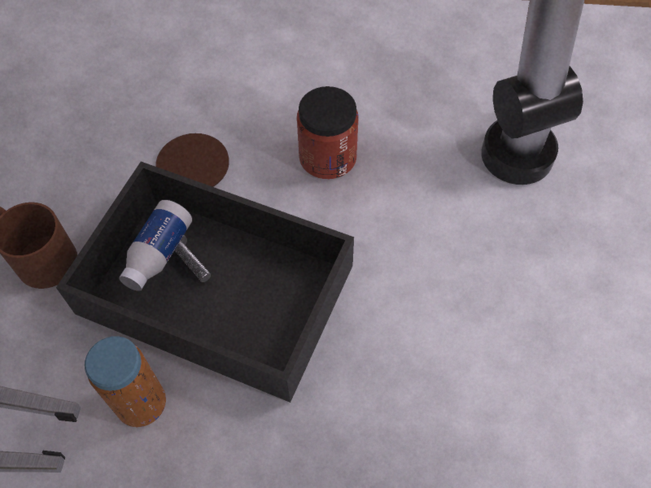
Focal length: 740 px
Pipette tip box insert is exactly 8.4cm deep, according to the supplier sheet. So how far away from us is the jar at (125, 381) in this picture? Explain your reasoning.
Physical size ≈ 5.7 cm
Opposite edges: (101, 396), (149, 367)
Size in pixels = √((149 − 101)² + (396 − 367)²) = 56 px
Distance from the camera = focal length × physical size / size in pixels = 740 × 5.7 / 56 = 75.3 cm
